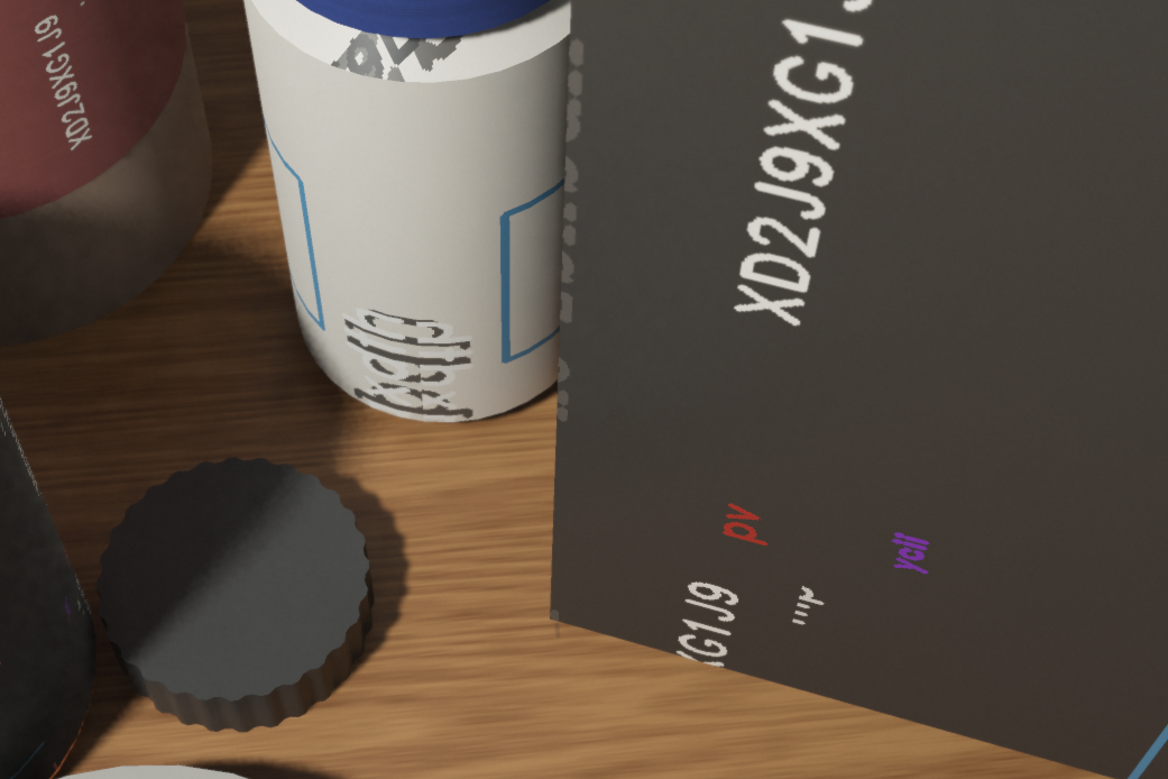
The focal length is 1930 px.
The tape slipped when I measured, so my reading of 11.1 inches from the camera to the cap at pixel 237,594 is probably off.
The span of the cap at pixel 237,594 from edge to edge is 1.9 inches.
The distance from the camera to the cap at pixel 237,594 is 13.7 inches.
